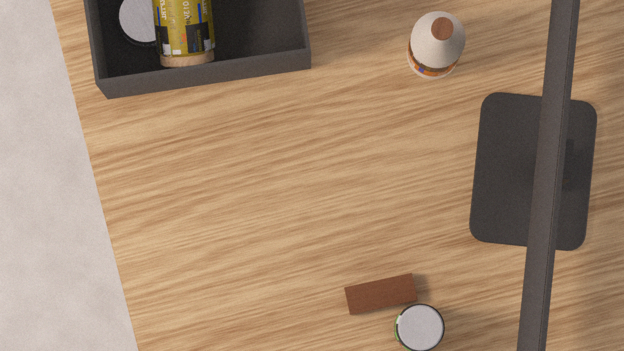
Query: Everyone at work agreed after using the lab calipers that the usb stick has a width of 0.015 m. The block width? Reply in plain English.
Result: About 0.04 m.
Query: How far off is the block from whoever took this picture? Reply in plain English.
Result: Somewhere near 3.84 m.
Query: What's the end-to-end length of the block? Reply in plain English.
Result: around 0.1 m
